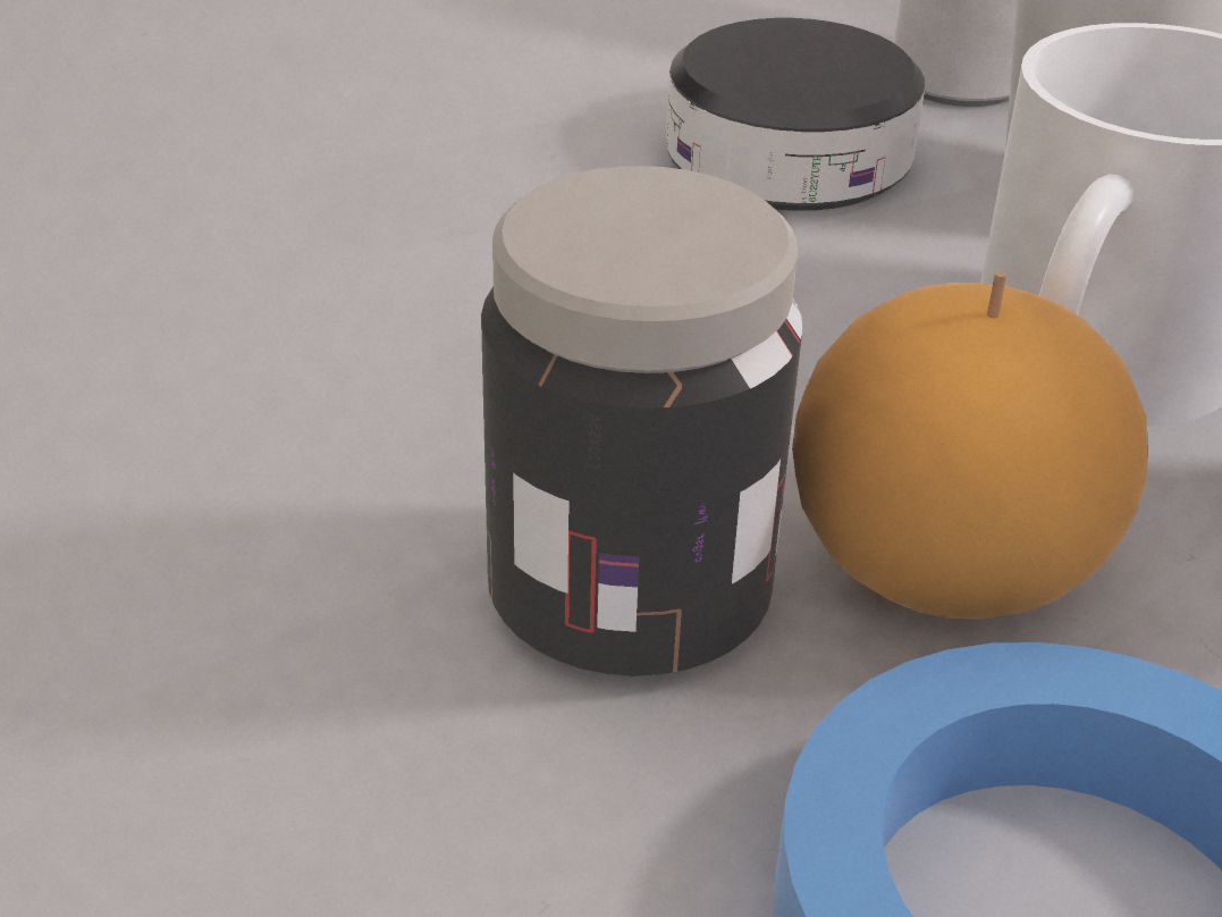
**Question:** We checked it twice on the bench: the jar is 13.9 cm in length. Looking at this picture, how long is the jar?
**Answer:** 13.9 cm.

